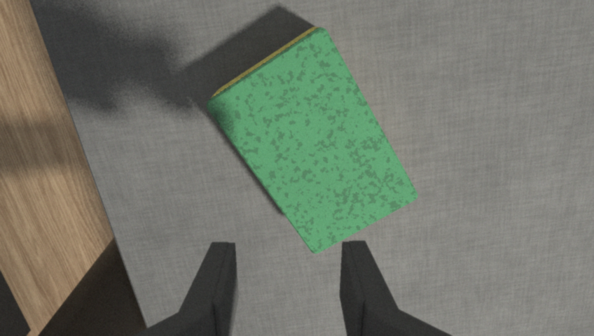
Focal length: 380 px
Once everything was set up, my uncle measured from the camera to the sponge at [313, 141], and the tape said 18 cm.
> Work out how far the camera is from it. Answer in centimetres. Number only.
18
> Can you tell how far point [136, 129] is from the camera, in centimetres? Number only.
21
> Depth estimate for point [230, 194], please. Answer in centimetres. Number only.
22.7
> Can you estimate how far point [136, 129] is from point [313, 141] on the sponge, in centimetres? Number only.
10.3
